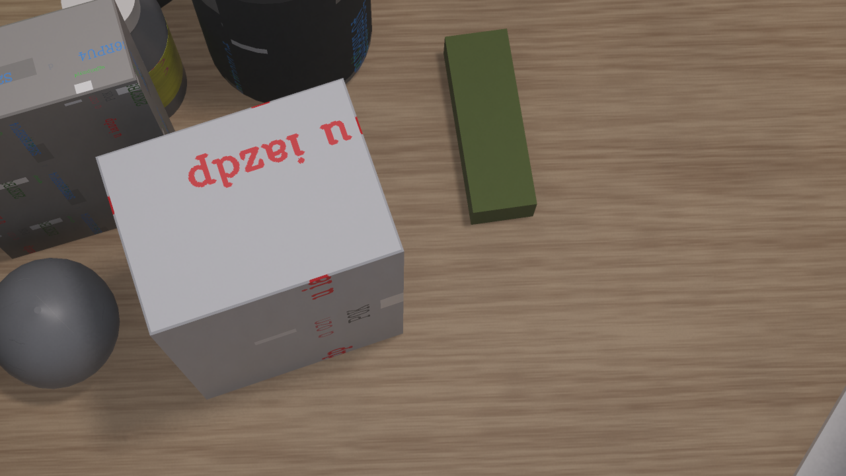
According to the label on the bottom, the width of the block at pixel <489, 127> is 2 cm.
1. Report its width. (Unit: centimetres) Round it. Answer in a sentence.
The physical width of the block at pixel <489, 127> comes out to 2 cm.
